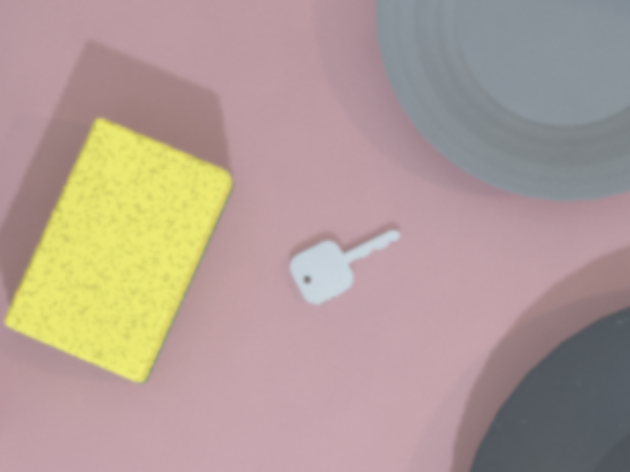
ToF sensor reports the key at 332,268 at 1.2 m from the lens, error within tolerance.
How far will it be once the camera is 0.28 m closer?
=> 0.92 m
